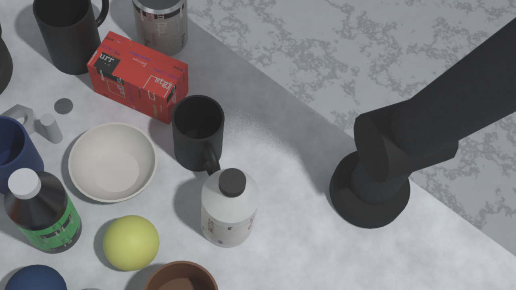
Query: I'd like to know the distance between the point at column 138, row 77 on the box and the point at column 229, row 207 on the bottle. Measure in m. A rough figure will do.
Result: They're about 0.23 m apart.
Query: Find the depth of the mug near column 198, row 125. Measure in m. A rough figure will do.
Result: The mug near column 198, row 125 sits about 0.84 m away.
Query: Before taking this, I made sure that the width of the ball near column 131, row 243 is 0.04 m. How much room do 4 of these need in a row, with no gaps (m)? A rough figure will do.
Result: That would be 0.16 m.
